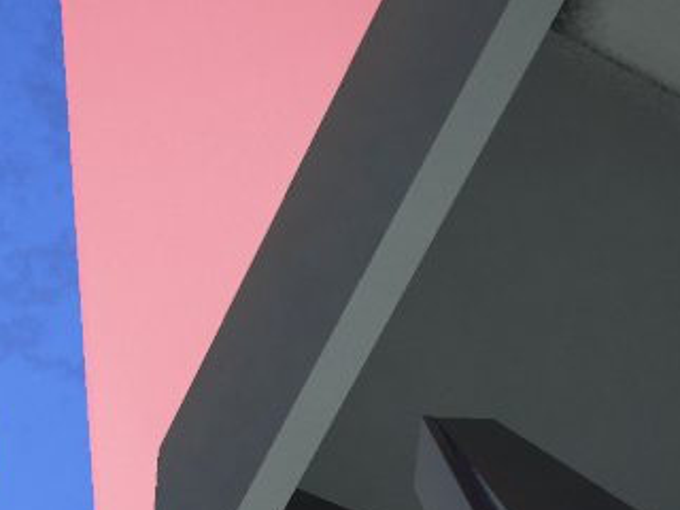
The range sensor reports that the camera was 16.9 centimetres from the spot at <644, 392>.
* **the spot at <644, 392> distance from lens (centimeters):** 16.9
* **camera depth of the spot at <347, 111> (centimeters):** 13.1
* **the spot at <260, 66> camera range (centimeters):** 14.4
